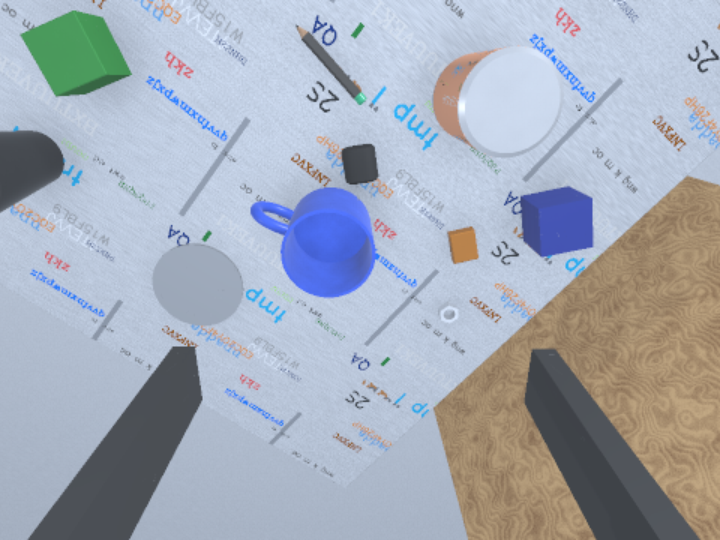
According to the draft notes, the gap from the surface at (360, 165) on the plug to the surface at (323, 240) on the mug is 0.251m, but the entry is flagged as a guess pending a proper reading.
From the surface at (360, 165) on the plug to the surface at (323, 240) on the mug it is 0.091m.
